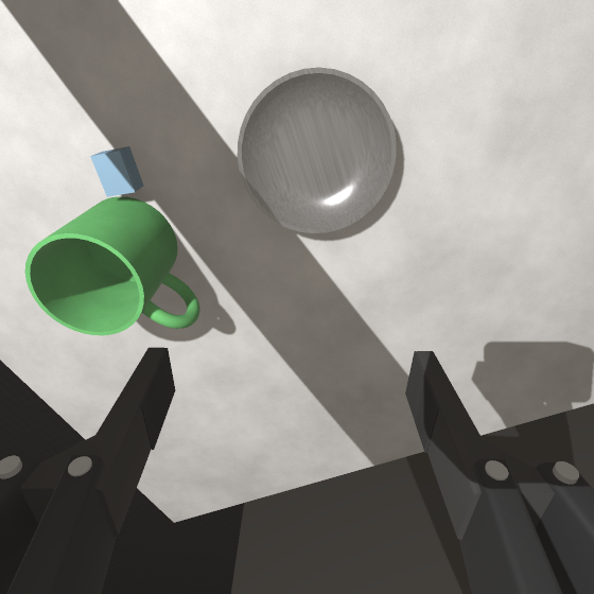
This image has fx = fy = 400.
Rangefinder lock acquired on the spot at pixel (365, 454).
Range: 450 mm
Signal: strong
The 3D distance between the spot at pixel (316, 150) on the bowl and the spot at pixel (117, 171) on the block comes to 141 mm.
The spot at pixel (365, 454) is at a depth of 450 mm.
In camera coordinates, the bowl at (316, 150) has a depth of 285 mm.
